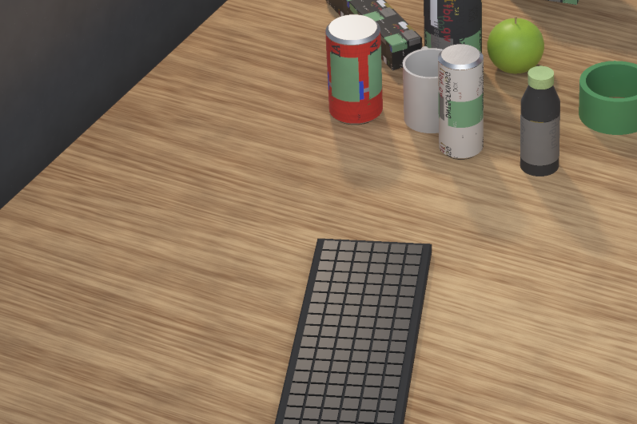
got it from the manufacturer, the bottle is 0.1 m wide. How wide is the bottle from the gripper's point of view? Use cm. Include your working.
Actual size: about 10.0 cm (given)
There's nothing to calculate: the width is 10.0 cm.
